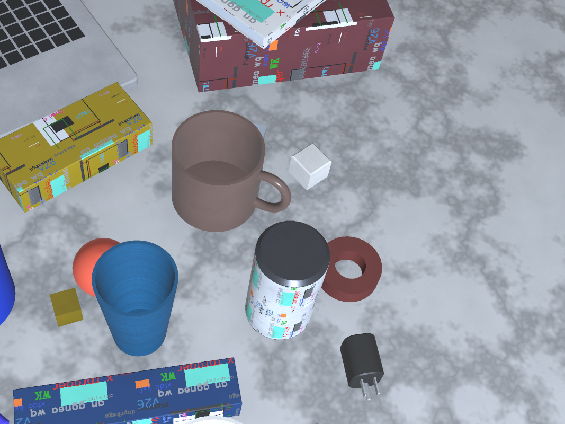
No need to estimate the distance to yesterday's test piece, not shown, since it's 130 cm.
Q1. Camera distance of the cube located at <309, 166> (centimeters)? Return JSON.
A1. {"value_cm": 87.1}

